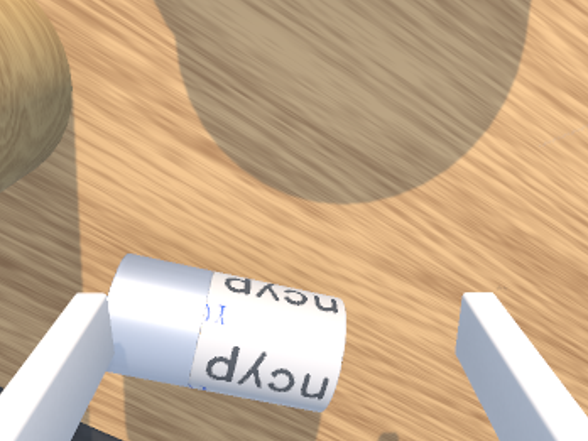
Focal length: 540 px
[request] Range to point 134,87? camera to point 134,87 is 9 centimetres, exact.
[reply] 9 centimetres
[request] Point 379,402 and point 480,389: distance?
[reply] 5.3 centimetres
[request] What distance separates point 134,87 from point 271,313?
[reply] 4.4 centimetres
